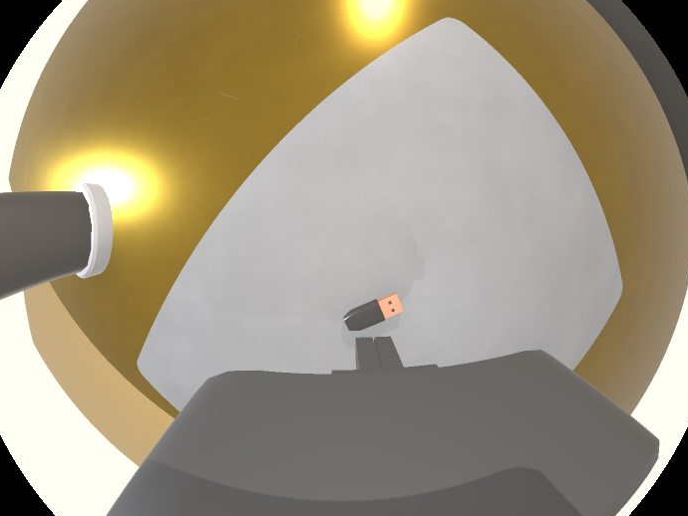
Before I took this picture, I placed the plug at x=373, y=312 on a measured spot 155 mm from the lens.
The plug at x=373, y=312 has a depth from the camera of 155 mm.
